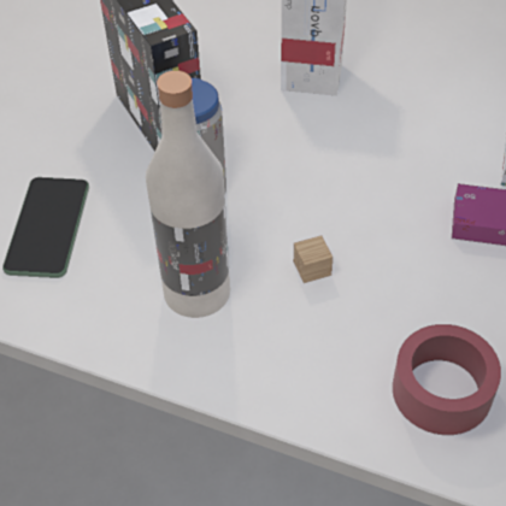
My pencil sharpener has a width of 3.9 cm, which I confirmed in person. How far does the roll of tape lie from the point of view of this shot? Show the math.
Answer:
Actual size ≈ 10.1 cm
Opposite edges: (395, 367), (495, 392)
Apparent size = √((495 - 395)² + (392 - 367)²) = 103 px
Focal length ≈ 920 px
Distance from the camera = focal length · actual size / apparent size = 920 · 10.1 / 103 = 90.2 cm
